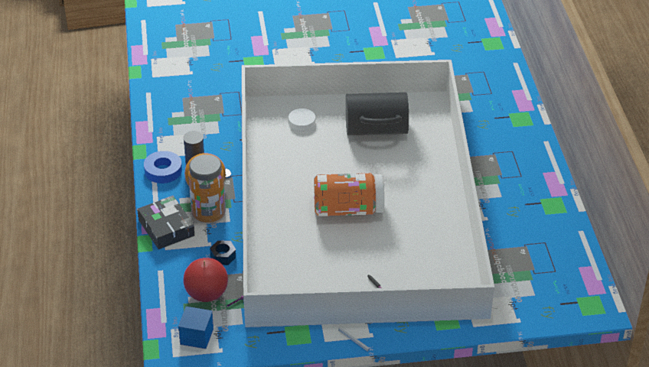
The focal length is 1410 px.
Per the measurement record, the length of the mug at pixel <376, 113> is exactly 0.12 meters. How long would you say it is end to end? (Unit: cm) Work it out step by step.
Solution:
Actual size = 12.0 cm (from the question)
No estimate is needed, so the answer is 12.0 cm.
